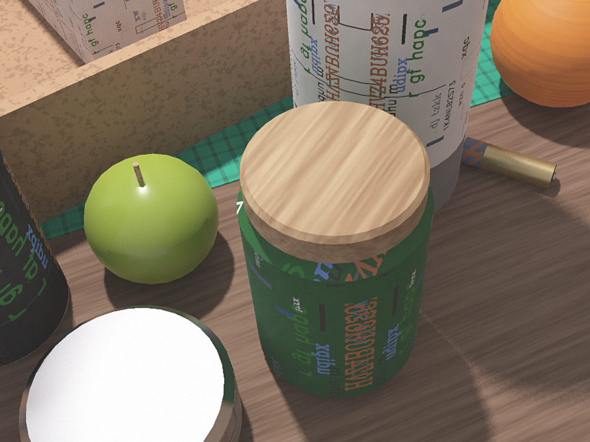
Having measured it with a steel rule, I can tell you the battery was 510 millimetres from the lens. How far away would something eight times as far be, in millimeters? 4080 millimetres
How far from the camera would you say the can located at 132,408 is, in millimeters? 374 millimetres
